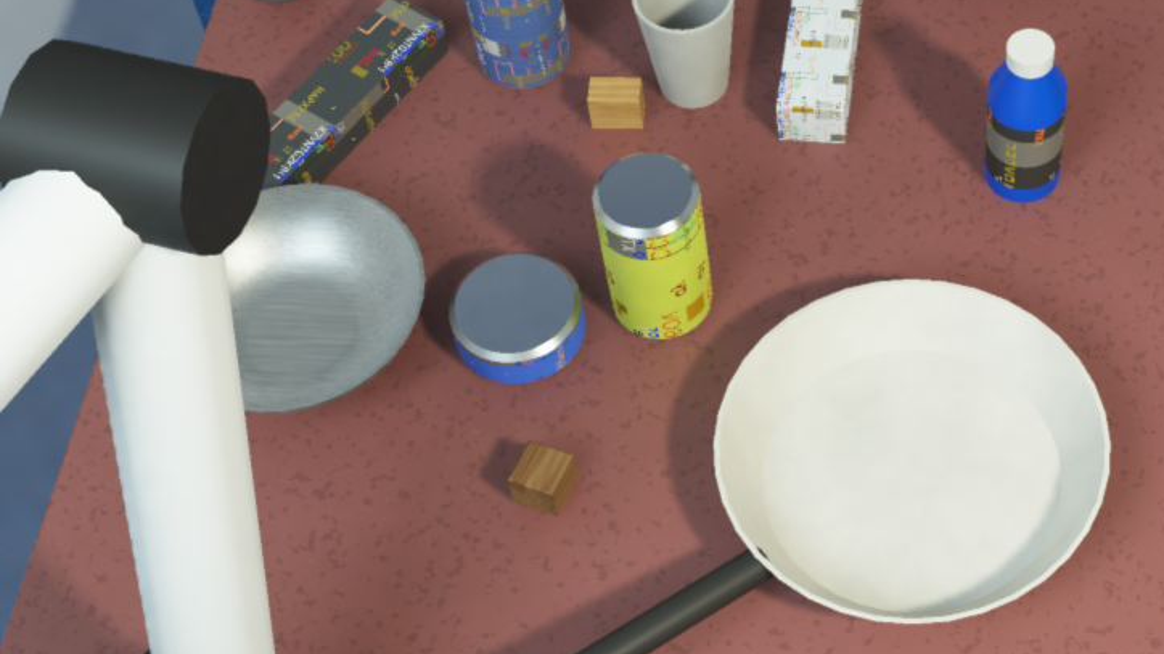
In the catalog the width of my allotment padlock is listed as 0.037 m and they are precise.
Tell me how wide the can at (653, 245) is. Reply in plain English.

Measured across, the can at (653, 245) comes to 0.06 m.

